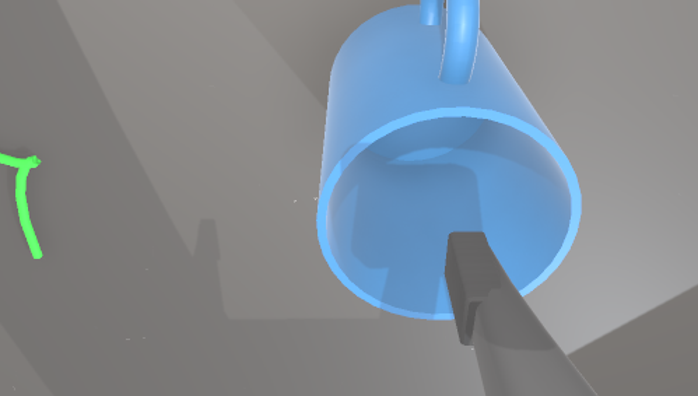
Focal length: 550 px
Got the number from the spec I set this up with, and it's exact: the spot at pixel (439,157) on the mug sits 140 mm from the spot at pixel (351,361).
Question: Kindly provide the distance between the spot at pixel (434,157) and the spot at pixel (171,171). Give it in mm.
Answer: 118 mm

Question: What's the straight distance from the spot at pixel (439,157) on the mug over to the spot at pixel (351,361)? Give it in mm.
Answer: The stated value is 140 mm.

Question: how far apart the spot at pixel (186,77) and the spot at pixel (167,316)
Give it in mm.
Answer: 140 mm

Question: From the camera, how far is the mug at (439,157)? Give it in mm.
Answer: Depth: 238 mm.

